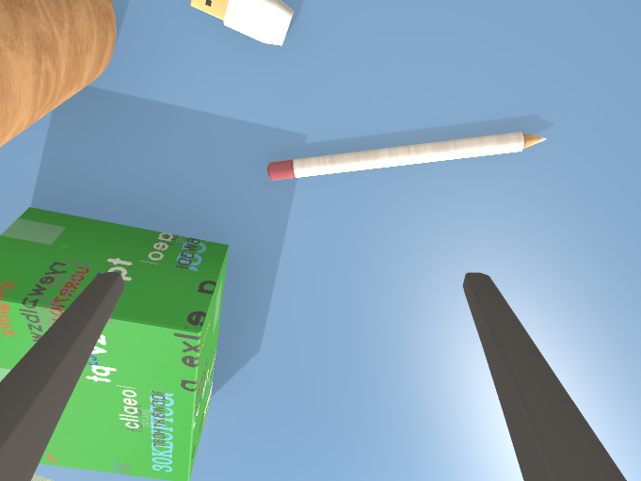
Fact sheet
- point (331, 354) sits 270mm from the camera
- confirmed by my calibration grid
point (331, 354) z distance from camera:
270mm
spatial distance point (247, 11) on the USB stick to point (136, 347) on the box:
137mm
